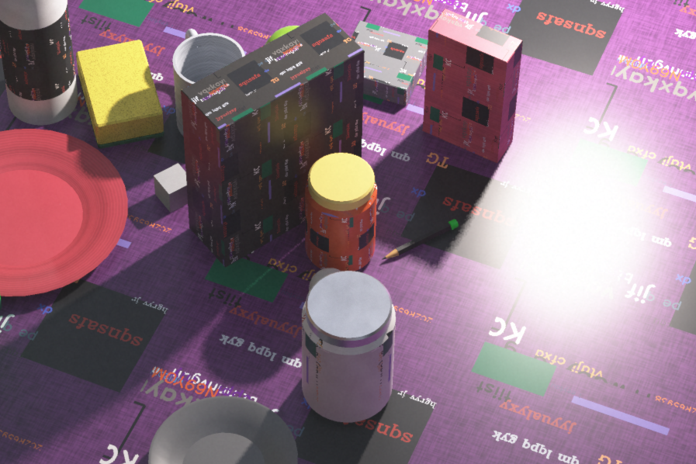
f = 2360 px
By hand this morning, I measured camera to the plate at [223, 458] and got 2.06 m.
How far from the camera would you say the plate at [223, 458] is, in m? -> 2.06 m
